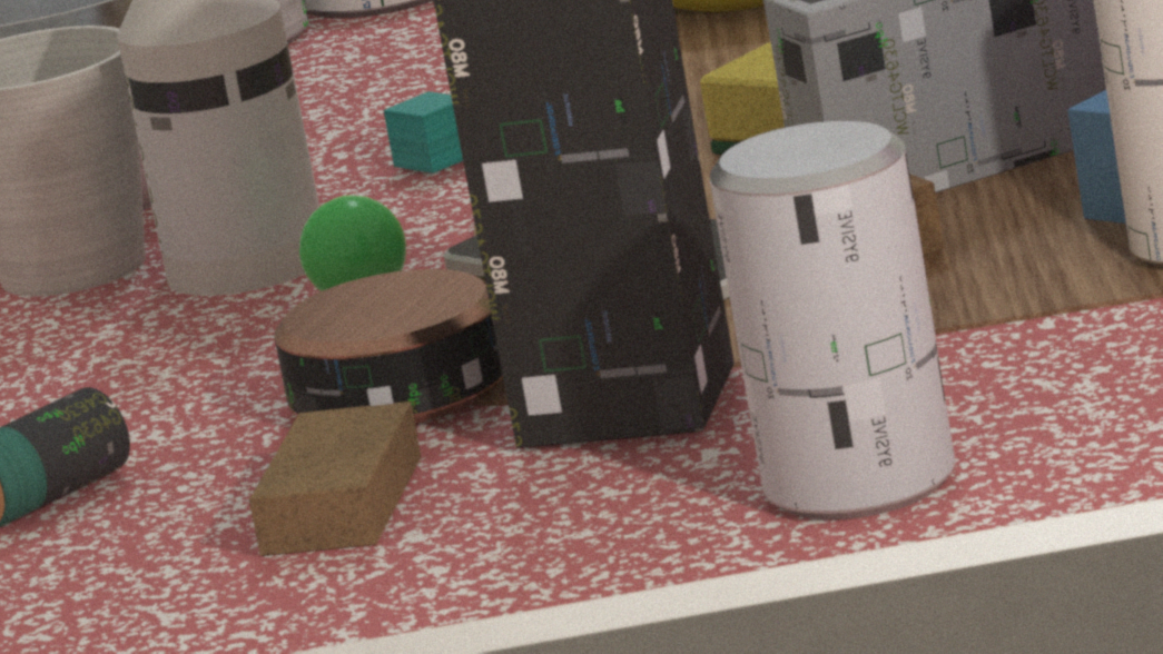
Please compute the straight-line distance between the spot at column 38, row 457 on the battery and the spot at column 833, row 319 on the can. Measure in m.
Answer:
0.32 meters
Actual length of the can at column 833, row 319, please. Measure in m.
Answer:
0.13 meters
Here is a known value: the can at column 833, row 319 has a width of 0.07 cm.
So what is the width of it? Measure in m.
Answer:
I think there's been a mix-up: it looks like 0.07 meters, not 0.07 cm.
